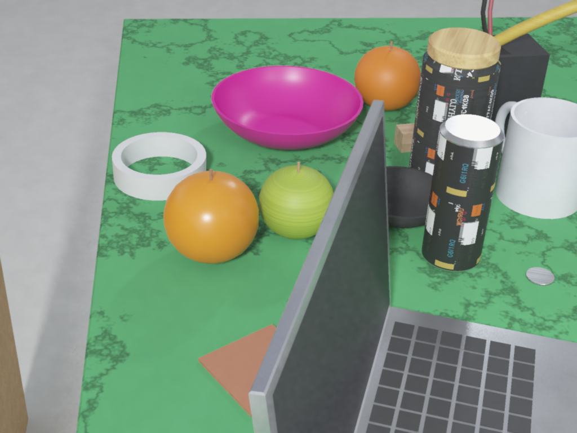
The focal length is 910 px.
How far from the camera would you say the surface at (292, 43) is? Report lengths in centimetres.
121.3 cm
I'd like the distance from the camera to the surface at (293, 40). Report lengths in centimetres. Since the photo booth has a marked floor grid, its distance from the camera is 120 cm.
120 cm
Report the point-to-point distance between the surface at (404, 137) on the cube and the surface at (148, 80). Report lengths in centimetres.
32.6 cm
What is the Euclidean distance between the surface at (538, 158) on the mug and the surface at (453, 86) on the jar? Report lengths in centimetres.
10.4 cm
